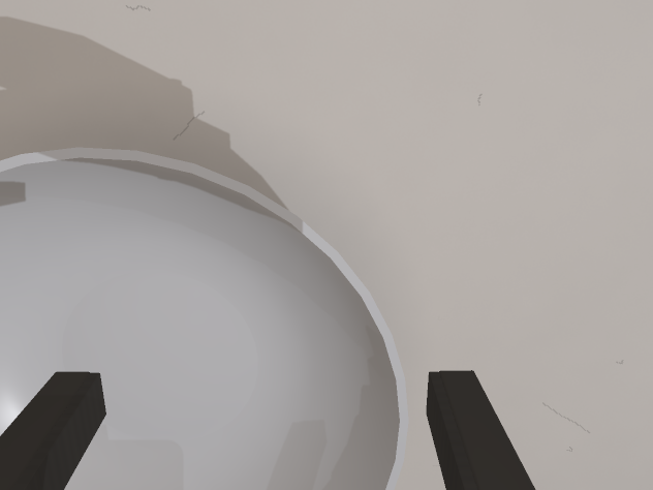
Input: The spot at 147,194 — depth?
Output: Approx. 7.9 in
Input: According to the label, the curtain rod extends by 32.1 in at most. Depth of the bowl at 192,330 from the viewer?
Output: Approx. 9.4 in
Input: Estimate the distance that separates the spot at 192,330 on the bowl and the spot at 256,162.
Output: Approx. 2.9 in
